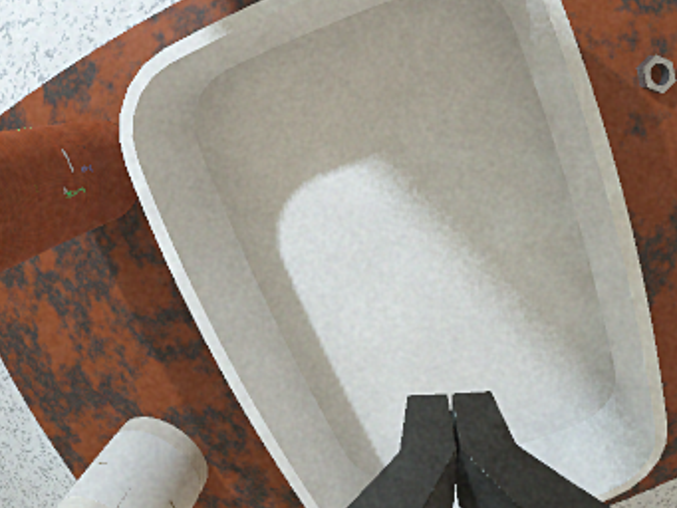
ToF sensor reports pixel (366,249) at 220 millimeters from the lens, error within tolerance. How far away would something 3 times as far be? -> 660 millimeters
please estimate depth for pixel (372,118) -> 202 millimeters
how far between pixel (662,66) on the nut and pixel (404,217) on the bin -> 133 millimeters
